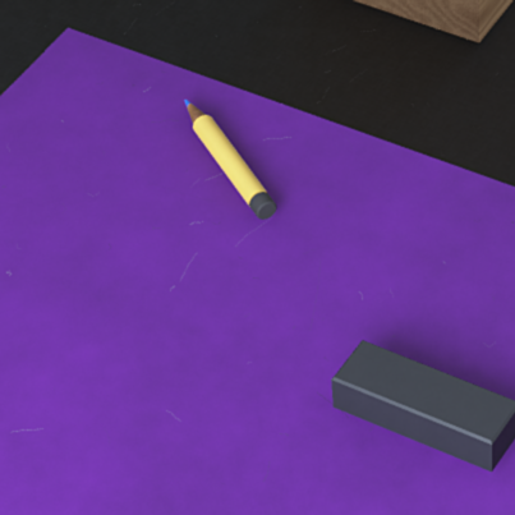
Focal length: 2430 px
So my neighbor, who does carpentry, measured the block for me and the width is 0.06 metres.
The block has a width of 0.06 metres.
